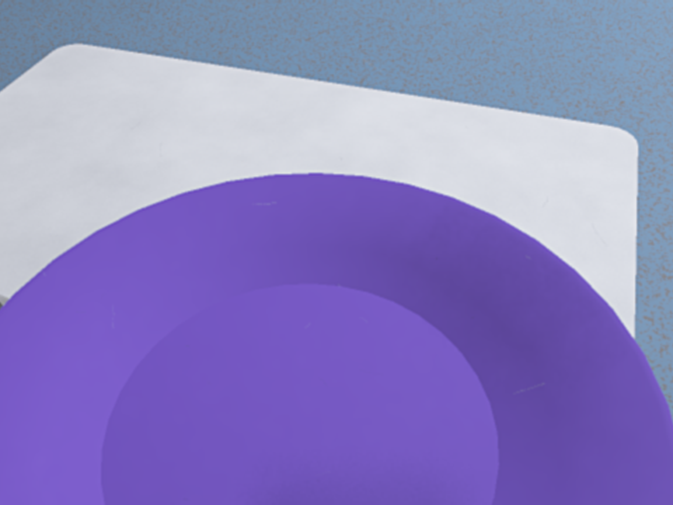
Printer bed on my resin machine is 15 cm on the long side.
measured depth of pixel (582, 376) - 21.9 cm
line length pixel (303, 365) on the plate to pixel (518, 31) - 29.2 cm
